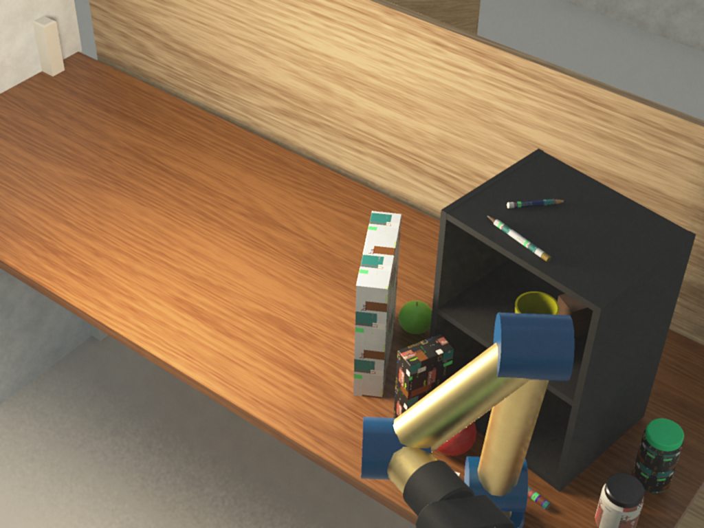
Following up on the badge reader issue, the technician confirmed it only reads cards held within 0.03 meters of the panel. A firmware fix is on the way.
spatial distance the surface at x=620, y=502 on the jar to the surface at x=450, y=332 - 0.42 meters
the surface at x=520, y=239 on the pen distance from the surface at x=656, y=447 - 0.43 meters
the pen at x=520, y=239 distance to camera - 1.74 meters
